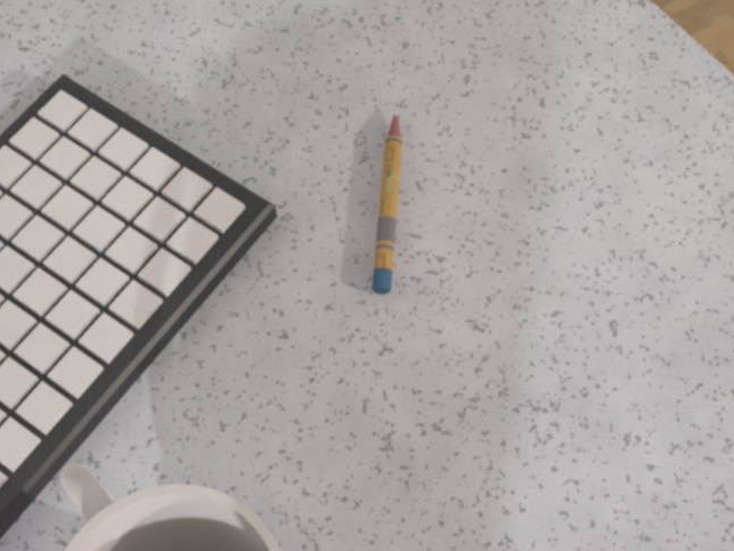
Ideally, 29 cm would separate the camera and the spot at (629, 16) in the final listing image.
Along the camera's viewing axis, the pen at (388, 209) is 52 cm out.
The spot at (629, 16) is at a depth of 58 cm.
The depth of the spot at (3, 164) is 53 cm.
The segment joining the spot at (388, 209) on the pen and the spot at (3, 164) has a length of 18 cm.
